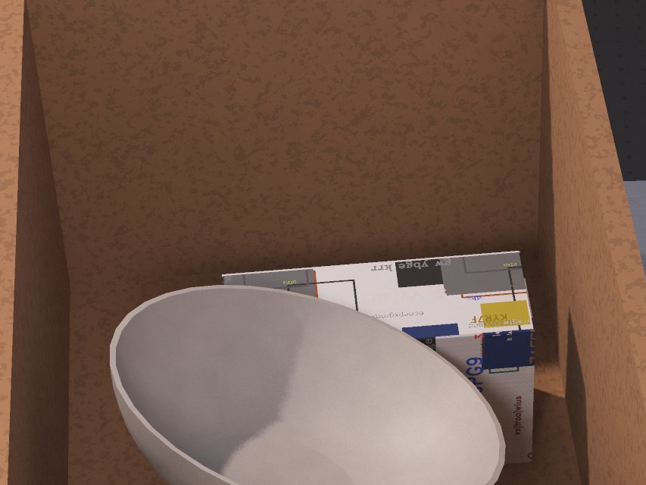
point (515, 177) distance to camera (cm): 141.4
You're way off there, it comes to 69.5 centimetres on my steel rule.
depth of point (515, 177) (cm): 69.5
